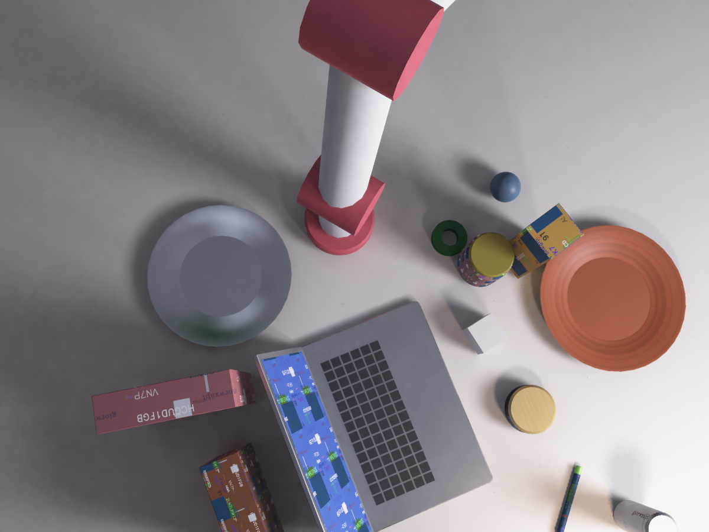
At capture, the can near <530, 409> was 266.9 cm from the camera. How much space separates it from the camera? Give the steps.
Distance from the camera ≈ 266.9 cm (your figure)
No estimate is needed, so the answer is 266.9 cm.
